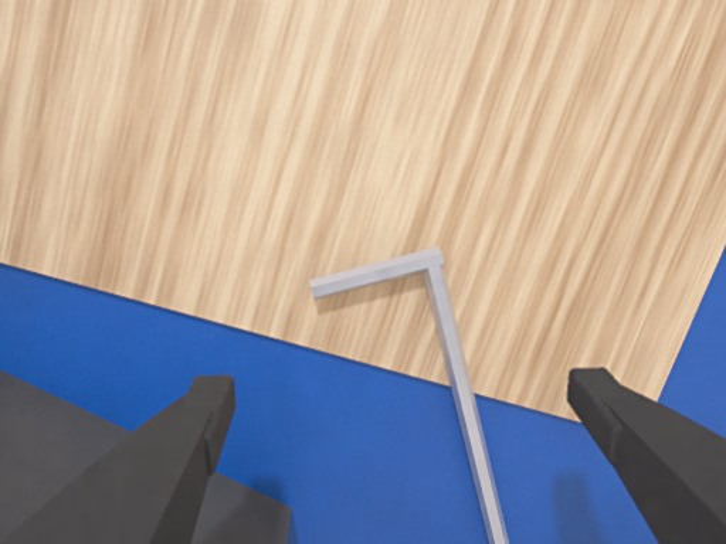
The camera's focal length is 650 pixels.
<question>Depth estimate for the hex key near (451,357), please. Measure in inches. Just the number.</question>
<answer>5</answer>
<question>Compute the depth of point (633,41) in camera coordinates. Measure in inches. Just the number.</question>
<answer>5</answer>
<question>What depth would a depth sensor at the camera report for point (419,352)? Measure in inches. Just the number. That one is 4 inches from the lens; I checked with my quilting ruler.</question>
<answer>4</answer>
